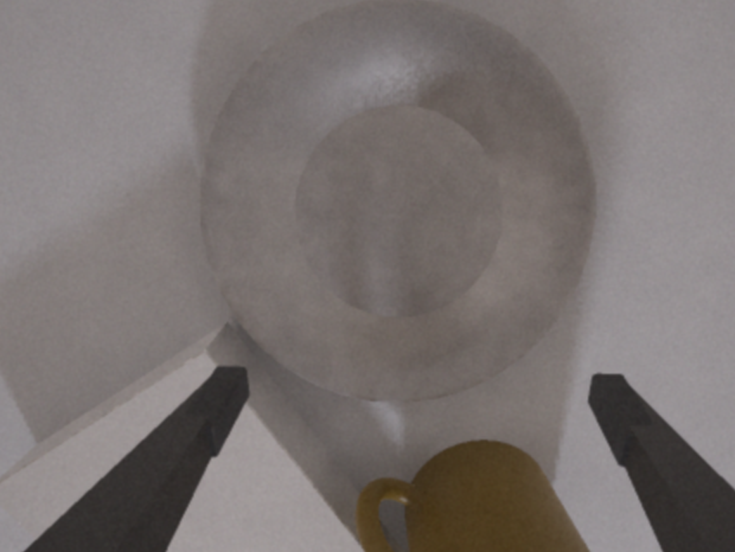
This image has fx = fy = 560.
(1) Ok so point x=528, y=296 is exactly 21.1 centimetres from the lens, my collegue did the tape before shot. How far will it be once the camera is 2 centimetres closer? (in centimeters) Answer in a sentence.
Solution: That would be 19.1 centimetres.
